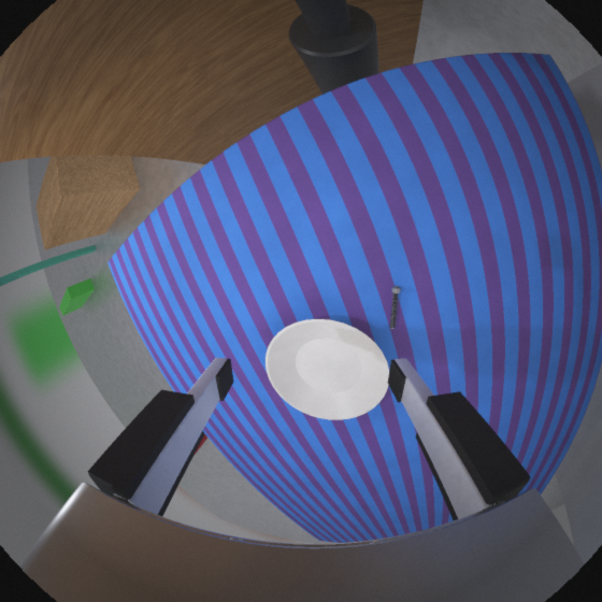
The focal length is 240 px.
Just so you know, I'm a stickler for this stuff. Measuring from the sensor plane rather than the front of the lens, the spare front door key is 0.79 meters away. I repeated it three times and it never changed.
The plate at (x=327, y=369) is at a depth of 0.278 meters.
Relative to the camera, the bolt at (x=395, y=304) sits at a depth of 0.224 meters.
